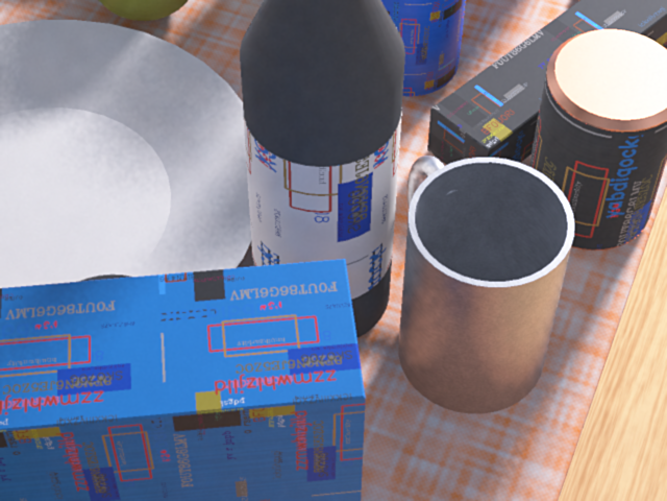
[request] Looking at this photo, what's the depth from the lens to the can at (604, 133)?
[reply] 72.7 centimeters.
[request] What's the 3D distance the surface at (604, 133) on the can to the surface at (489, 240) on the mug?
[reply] 8.3 centimeters.
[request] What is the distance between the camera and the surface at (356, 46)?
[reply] 61 centimeters.
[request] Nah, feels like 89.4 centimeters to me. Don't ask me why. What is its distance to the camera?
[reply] 61 centimeters.
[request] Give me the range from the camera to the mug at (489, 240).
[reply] 74.9 centimeters.
